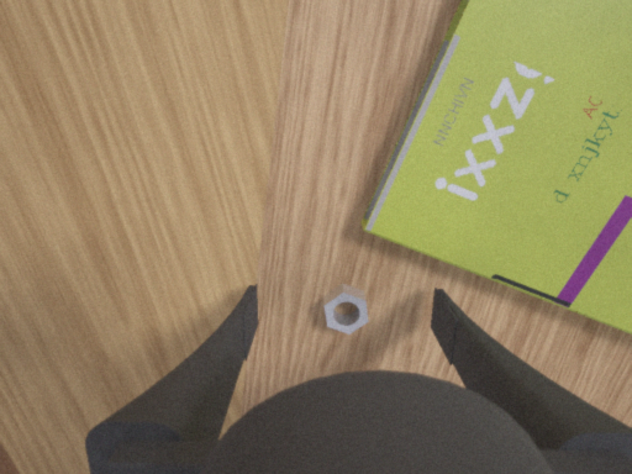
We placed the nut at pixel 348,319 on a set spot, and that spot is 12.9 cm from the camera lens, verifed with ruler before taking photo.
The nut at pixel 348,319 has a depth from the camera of 12.9 cm.
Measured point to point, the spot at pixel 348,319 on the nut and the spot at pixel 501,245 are 5.2 cm apart.
